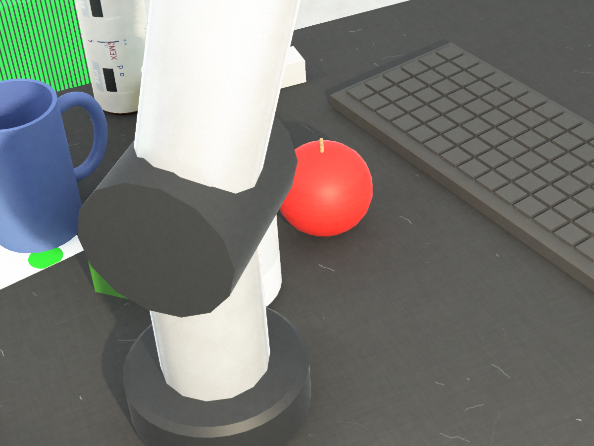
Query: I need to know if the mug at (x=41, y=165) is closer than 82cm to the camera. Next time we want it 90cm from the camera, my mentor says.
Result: yes
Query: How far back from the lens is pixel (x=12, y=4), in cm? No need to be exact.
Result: 225cm
